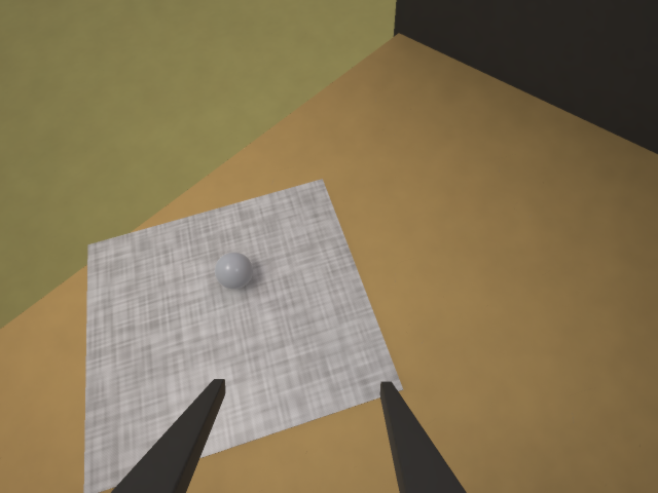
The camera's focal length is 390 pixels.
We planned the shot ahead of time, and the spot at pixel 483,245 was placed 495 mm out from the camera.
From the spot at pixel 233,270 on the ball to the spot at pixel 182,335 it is 100 mm.
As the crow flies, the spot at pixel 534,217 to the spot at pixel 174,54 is 2177 mm.
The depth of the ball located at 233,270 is 452 mm.
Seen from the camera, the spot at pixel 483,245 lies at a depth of 495 mm.
